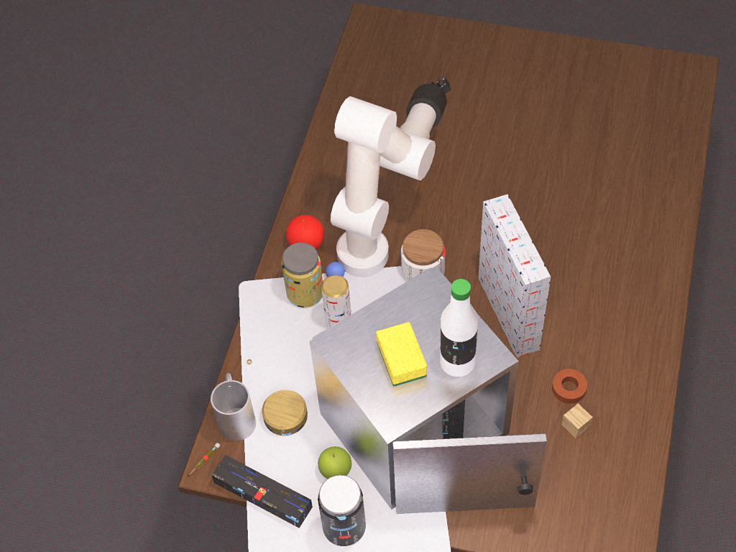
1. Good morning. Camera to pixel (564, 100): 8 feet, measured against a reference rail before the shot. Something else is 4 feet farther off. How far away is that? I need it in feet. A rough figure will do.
12 feet
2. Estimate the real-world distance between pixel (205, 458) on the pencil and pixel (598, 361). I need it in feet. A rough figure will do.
2 feet
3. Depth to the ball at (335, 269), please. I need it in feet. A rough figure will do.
7 feet
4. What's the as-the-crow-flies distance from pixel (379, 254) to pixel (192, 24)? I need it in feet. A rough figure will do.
5 feet
